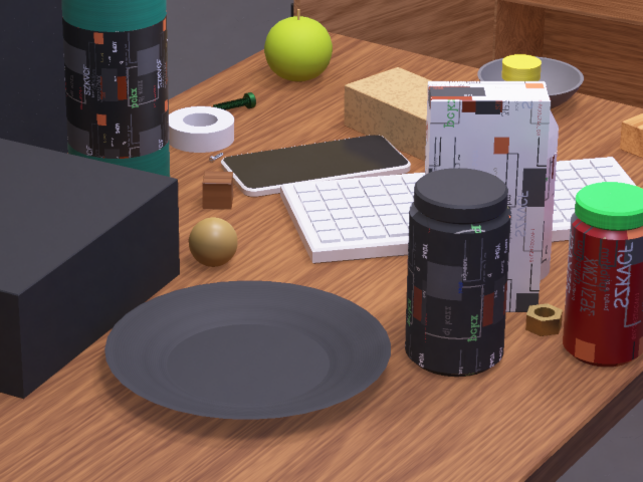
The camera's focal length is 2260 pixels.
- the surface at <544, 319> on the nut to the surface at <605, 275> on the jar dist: 0.09 metres
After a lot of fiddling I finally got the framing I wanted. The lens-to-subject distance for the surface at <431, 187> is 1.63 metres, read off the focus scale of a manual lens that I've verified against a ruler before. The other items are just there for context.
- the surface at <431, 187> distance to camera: 1.63 metres
